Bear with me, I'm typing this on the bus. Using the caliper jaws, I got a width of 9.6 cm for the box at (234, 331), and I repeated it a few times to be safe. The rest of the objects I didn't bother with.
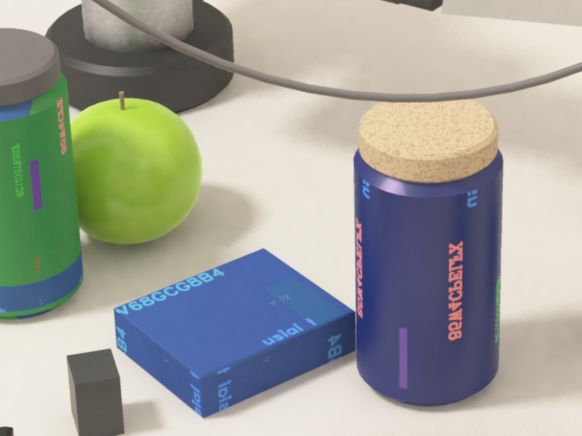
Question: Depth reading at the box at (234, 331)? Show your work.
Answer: Actual size ≈ 9.6 cm, as given
Edge pixels: (143, 369), (329, 294)
Size in the image = √((329 − 143)² + (369 − 294)²) = 201 px
Focal length ≈ 2170 px
Distance = focal length × actual size / size in the image = 2170 × 9.6 / 201 = 103.6 cm
